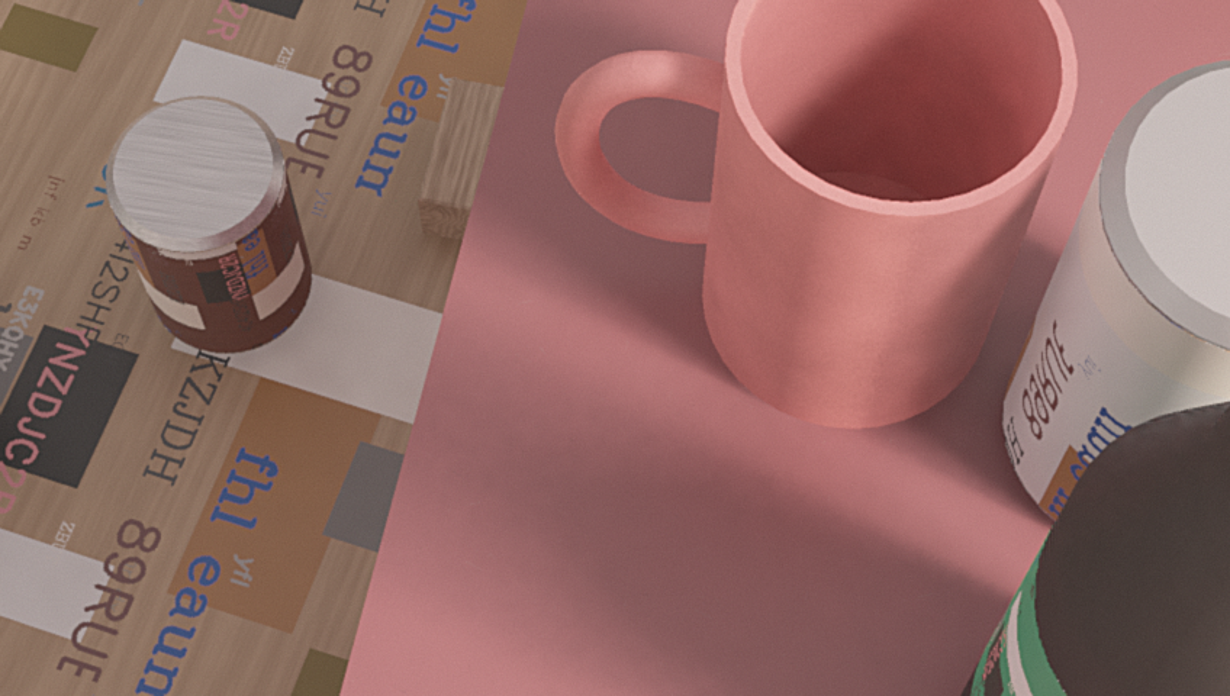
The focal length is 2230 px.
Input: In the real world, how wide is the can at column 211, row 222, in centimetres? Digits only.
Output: 7.1
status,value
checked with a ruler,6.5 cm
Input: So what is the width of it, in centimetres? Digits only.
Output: 6.5
